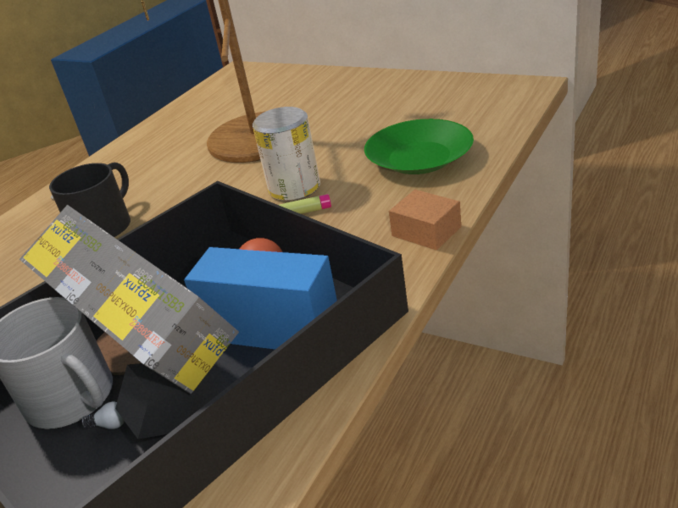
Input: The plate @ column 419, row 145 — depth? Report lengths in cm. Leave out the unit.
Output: 104
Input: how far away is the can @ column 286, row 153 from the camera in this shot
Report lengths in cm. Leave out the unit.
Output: 92
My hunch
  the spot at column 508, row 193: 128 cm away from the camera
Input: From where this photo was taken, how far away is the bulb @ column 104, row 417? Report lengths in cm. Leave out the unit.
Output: 65
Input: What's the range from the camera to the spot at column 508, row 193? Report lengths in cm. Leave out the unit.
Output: 135
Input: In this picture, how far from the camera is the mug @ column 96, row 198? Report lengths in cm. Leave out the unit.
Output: 93
